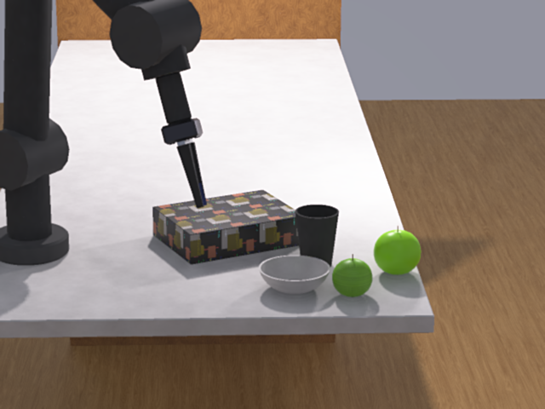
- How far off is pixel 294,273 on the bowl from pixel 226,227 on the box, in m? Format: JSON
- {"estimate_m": 0.16}
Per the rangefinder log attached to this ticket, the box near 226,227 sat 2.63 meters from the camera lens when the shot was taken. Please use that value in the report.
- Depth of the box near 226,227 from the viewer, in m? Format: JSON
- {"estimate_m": 2.63}
